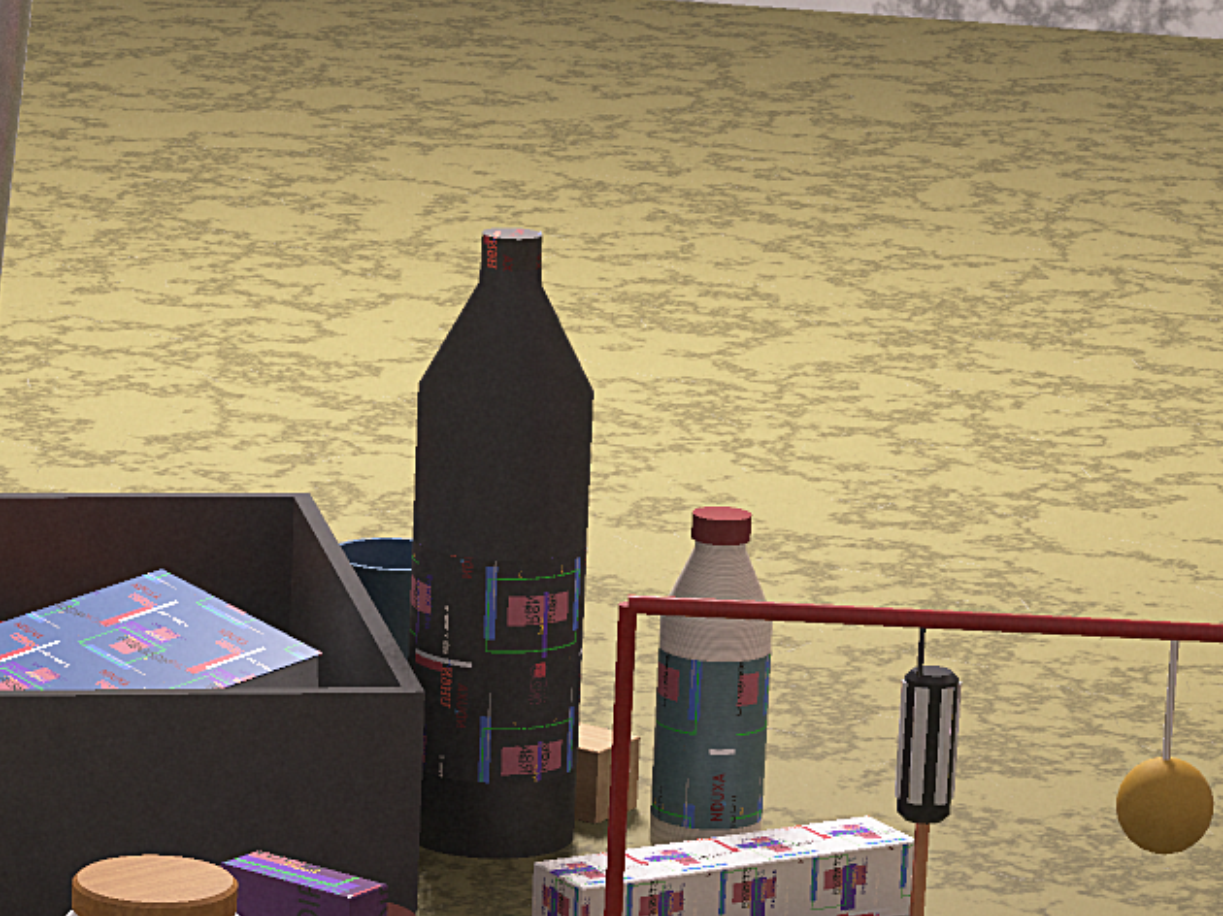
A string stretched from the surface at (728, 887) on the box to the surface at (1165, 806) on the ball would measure 31 cm.
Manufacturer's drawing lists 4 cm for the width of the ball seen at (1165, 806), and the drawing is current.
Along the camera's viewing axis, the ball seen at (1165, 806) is 229 cm out.
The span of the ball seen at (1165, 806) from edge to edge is 4 cm.
